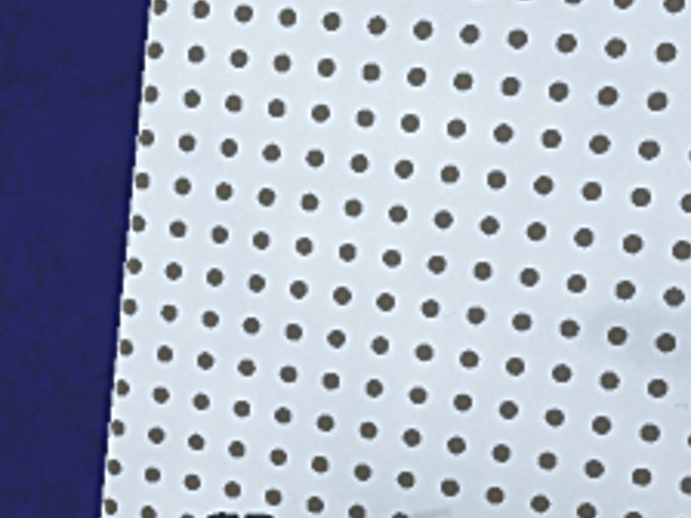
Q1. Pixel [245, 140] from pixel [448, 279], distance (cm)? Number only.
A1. 6

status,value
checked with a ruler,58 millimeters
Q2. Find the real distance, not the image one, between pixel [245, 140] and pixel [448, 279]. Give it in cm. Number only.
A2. 5.8

